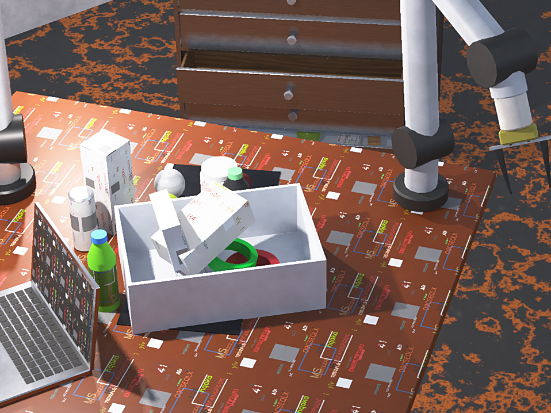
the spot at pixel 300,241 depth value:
3.2 metres
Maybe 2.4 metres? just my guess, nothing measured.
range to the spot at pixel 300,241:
3.2 metres
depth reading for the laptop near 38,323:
3 metres
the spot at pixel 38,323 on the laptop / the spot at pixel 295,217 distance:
0.6 metres
